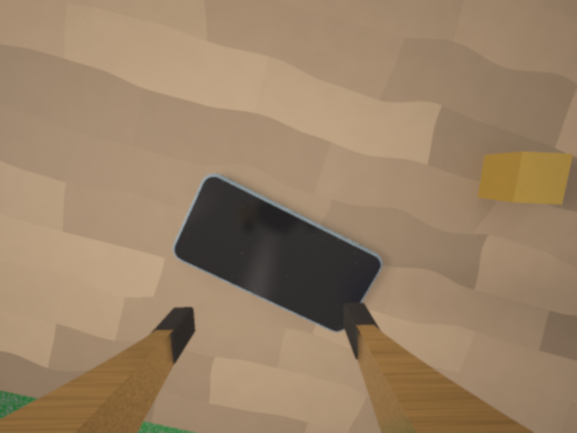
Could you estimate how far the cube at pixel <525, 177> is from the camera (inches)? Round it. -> 7 inches.
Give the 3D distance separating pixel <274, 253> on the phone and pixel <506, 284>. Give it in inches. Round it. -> 7 inches.
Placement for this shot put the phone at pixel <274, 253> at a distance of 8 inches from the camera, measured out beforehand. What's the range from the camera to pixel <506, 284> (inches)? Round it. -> 9 inches.
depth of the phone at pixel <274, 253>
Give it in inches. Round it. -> 8 inches.
